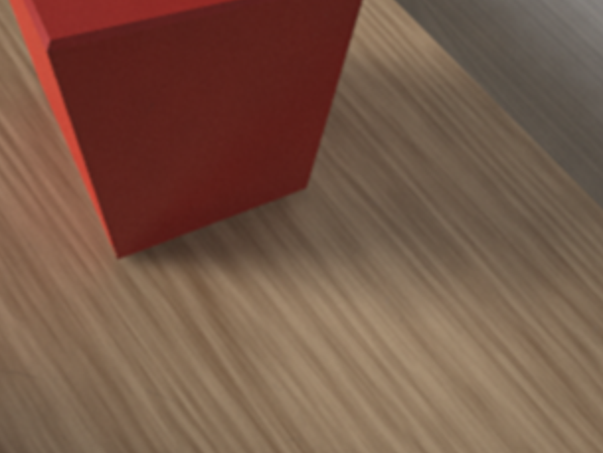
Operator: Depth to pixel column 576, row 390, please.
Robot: Roughly 0.138 metres from the viewpoint.
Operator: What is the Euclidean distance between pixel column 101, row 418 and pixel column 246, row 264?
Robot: Estimated: 0.045 metres.
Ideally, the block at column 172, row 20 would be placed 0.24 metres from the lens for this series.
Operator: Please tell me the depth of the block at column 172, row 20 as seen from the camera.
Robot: I'd estimate 0.082 metres.
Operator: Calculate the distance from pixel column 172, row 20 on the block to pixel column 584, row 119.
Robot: Roughly 0.448 metres.
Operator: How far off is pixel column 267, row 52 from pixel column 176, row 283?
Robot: Around 0.062 metres, point to point.
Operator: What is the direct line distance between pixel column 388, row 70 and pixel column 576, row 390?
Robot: Just about 0.105 metres.
